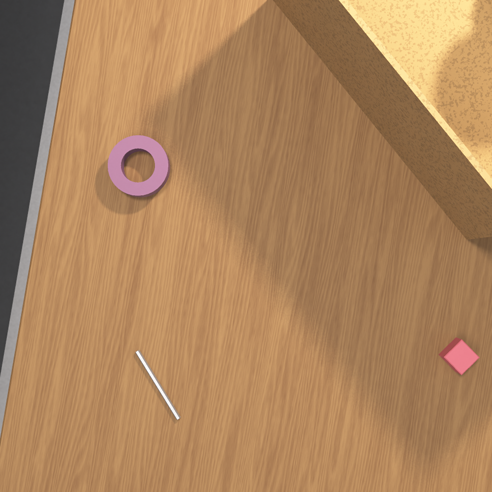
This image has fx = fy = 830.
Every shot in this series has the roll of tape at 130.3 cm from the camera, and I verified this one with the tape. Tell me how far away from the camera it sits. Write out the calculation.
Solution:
Distance from the camera ~ 130.3 cm (given)
So the depth is 130.3 cm.
